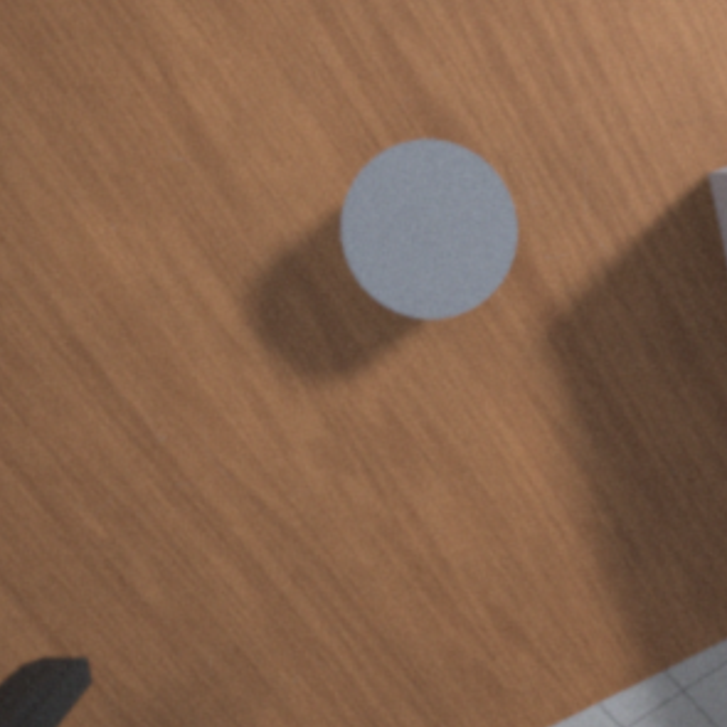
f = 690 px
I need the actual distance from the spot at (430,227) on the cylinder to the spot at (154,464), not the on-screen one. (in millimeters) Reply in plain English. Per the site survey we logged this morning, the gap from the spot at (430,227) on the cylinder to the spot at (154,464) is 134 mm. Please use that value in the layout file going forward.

The straight-line distance between the spot at (430,227) on the cylinder and the spot at (154,464) is 134 mm.

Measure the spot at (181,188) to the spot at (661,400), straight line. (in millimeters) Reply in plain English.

A straight line from the spot at (181,188) to the spot at (661,400) would be 158 mm long.

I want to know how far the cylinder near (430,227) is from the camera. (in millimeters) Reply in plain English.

The cylinder near (430,227) sits 153 mm from the camera.

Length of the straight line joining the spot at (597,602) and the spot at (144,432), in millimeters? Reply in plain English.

The straight-line distance between the spot at (597,602) and the spot at (144,432) is 160 mm.

